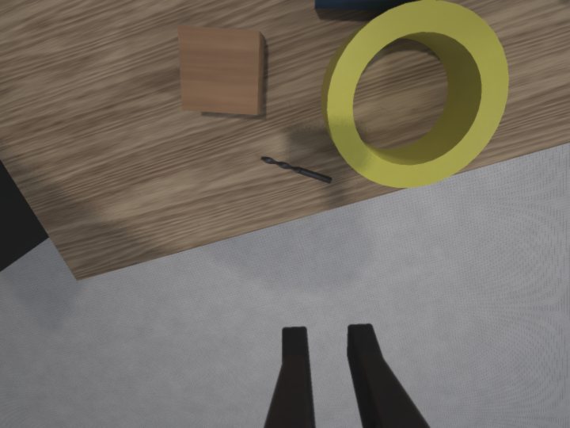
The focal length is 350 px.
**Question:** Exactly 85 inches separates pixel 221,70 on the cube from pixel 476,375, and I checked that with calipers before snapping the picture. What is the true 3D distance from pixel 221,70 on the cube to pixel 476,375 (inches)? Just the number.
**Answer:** 85

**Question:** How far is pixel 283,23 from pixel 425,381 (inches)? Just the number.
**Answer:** 81

